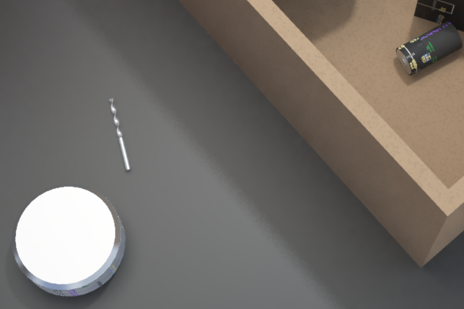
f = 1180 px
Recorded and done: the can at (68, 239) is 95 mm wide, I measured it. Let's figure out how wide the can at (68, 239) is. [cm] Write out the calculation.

Actual size ≈ 9.5 cm, as given
No estimate is needed, so the answer is 9.5 cm.
